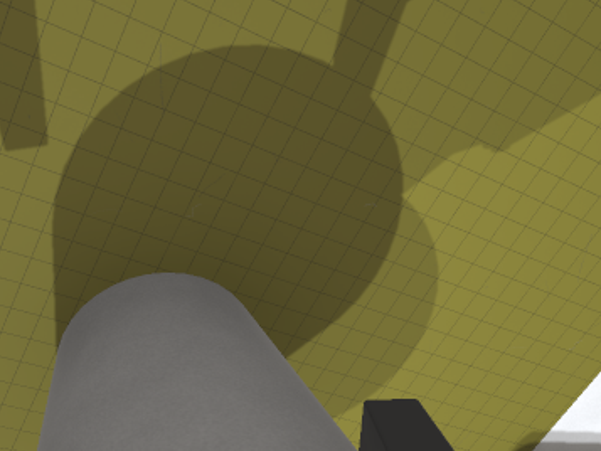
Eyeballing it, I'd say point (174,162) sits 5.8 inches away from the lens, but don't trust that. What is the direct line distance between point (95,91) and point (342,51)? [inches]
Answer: 2.5 inches
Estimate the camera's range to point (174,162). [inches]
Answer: 6.9 inches
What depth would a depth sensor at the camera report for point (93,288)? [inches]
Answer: 7.2 inches
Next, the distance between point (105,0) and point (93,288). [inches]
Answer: 3.1 inches
